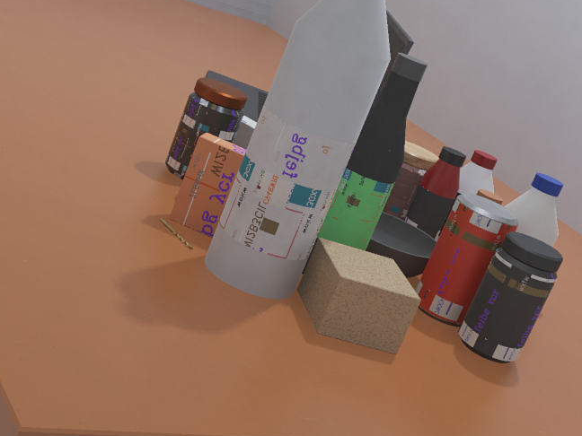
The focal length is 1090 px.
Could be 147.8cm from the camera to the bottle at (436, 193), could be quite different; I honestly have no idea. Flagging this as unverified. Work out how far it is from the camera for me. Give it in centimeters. about 126.7cm
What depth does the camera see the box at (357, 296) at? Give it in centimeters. about 93.4cm
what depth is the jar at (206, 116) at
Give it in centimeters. about 118cm
